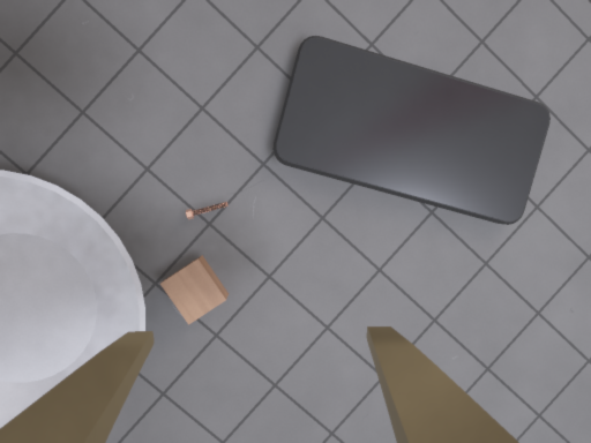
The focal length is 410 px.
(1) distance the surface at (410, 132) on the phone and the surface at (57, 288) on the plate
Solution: 20.3 centimeters
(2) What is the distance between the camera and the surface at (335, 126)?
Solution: 21.2 centimeters
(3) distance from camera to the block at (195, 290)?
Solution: 20.7 centimeters
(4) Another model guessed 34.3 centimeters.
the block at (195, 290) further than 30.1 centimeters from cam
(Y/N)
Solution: N
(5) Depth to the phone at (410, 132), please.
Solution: 21.5 centimeters
